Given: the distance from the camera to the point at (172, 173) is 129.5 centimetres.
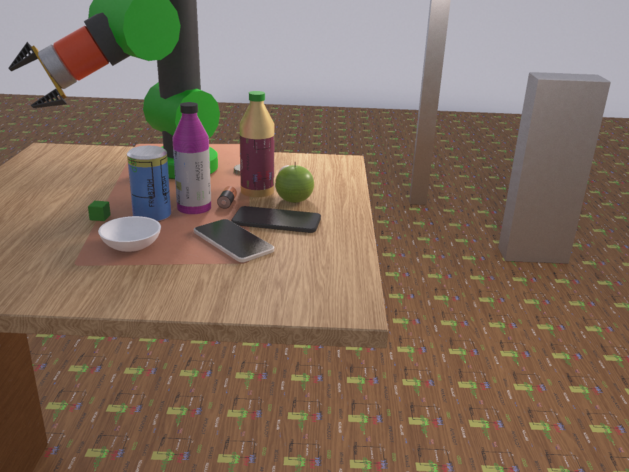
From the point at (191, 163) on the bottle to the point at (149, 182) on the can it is 8.2 centimetres.
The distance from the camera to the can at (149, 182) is 107.3 centimetres.
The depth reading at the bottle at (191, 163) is 110.8 centimetres.
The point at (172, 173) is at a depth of 129.5 centimetres.
